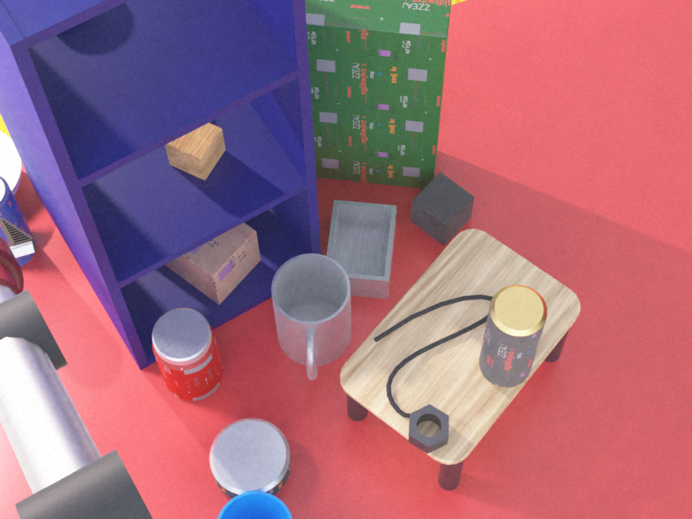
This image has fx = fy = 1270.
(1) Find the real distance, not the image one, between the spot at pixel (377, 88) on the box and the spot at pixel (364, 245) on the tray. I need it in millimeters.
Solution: ~212 millimeters
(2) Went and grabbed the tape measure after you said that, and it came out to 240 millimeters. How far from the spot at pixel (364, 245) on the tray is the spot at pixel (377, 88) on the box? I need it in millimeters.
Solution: It comes to 240 millimeters.
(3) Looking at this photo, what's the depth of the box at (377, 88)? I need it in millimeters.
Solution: The depth is 1525 millimeters.
